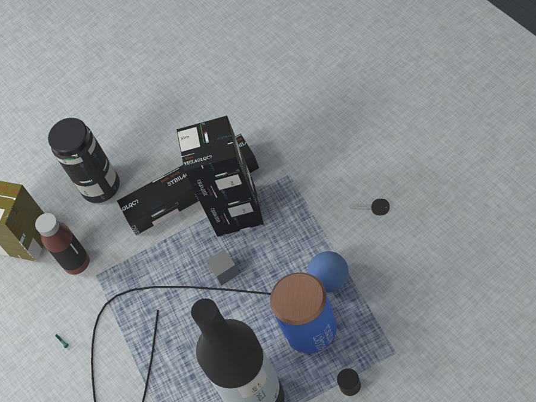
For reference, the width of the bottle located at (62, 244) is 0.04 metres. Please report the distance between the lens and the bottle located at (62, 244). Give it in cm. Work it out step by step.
Real size ≈ 4.0 cm (from the question)
Opposite edges: (50, 252), (73, 234)
Size in the image = √((73 − 50)² + (252 − 234)²) = 29 px
Focal length ≈ 1100 px
Distance from the camera = focal length × real size ÷ size in the image = 1100 × 4.0 ÷ 29 = 151.7 cm
